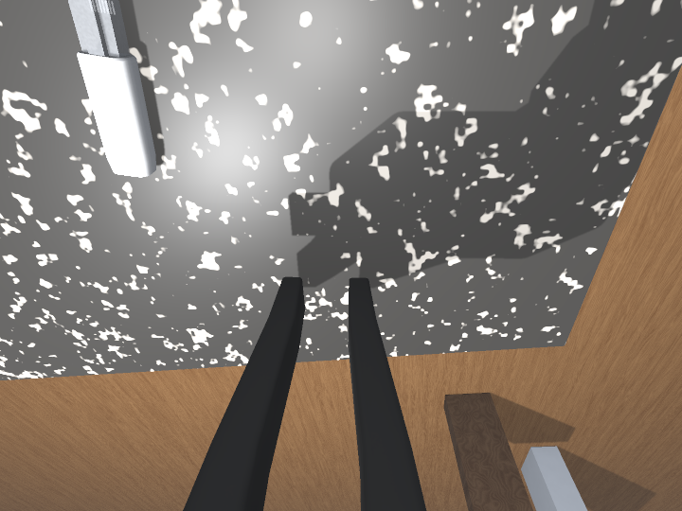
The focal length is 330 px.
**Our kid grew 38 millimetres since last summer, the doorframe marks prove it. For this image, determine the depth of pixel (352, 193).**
About 144 millimetres from the camera.

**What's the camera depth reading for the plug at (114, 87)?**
Looks like 110 millimetres.

